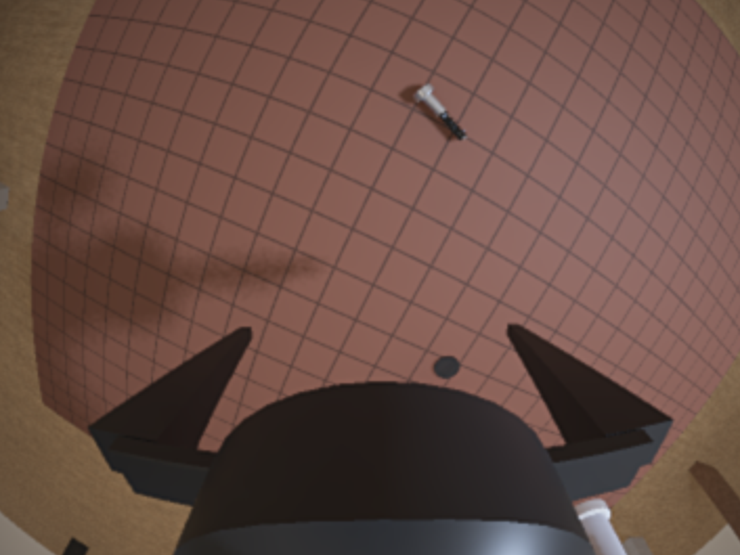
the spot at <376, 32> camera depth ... 0.202m
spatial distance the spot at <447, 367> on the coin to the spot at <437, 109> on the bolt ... 0.193m
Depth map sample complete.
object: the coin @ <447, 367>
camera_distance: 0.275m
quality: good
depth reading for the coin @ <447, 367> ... 0.275m
